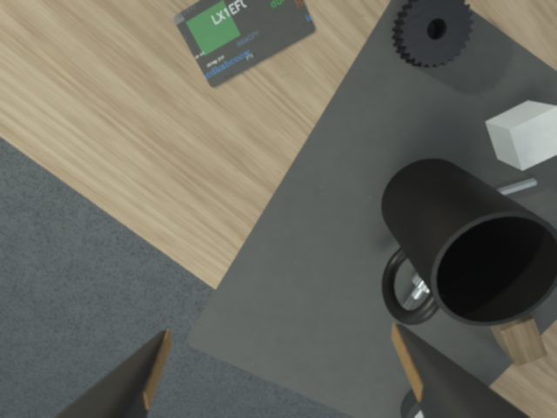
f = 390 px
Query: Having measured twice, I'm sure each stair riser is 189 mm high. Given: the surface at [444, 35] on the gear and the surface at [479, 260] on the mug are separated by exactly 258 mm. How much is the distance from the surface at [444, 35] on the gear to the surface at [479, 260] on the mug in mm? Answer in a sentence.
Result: Measured point to point, the surface at [444, 35] on the gear and the surface at [479, 260] on the mug are 258 mm apart.
